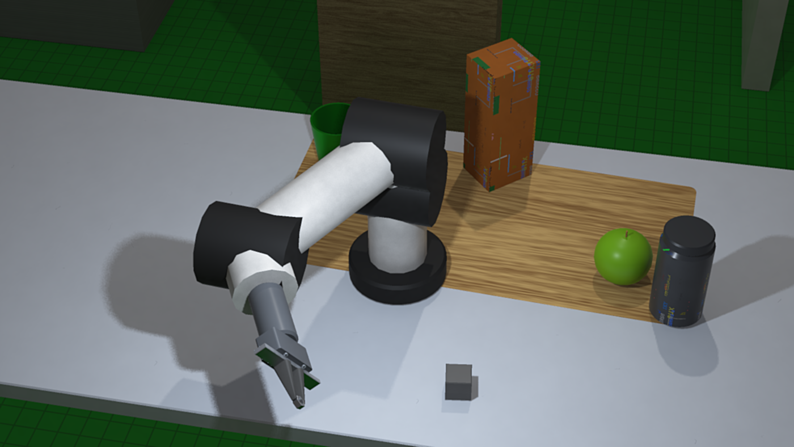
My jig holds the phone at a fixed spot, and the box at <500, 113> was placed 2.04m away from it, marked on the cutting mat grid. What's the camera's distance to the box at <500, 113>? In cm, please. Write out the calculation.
Depth = 204.0 cm (given)
Answer: 204.0 cm
